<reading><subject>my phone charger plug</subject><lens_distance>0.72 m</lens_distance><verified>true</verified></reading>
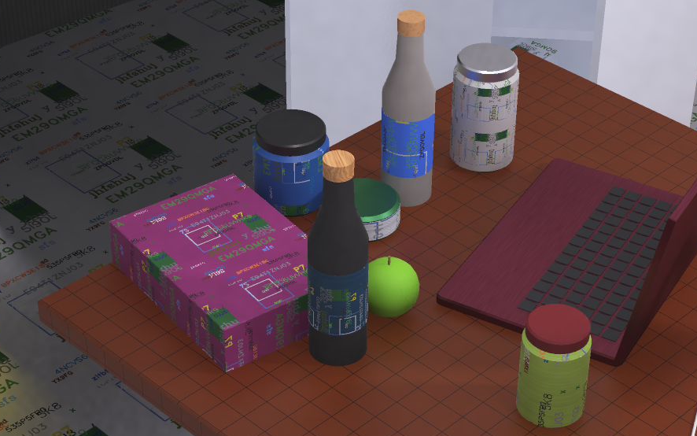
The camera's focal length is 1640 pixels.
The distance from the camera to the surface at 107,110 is 3.59 m.
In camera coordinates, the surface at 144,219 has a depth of 1.77 m.
